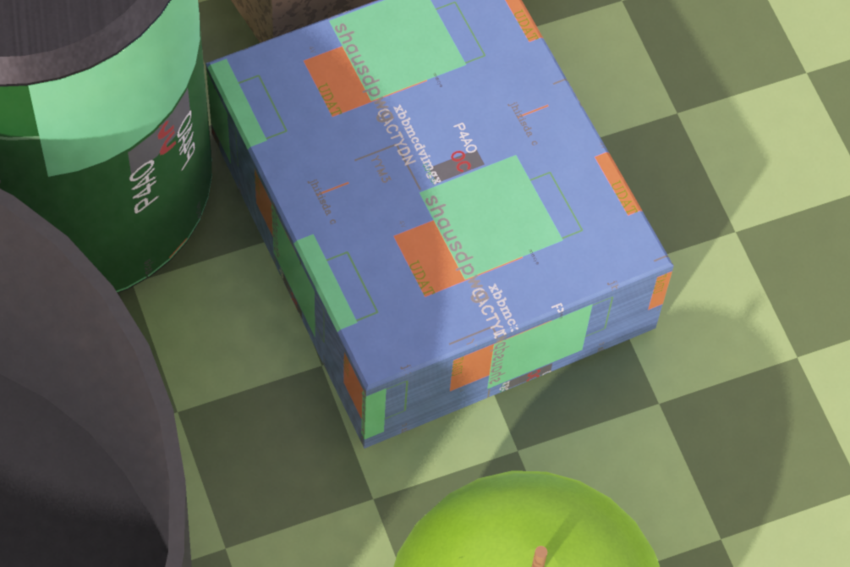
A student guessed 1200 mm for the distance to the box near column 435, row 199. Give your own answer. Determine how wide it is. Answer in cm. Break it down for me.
Distance from the camera ≈ 55.5 cm
Opposite edges: (278, 269), (589, 119)
Apparent size = √((589 − 278)² + (269 − 119)²) = 345 px
Focal length ≈ 2320 px
Physical size = distance from the camera × apparent size / focal length = 55.5 × 345 / 2320 = 8.3 cm
